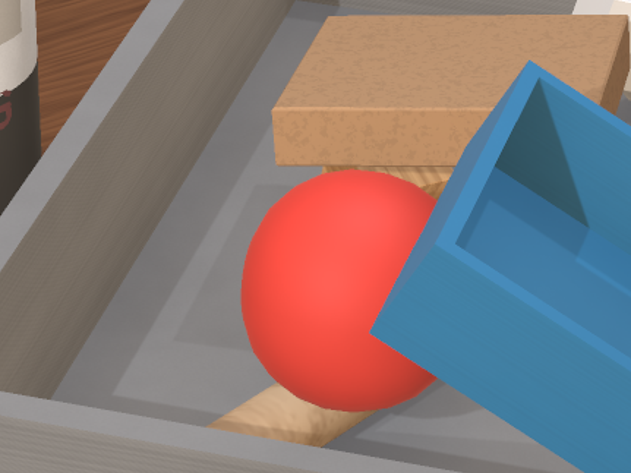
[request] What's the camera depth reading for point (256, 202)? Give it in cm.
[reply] 112.6 centimetres
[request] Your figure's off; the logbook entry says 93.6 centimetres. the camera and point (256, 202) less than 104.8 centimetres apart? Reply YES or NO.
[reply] YES
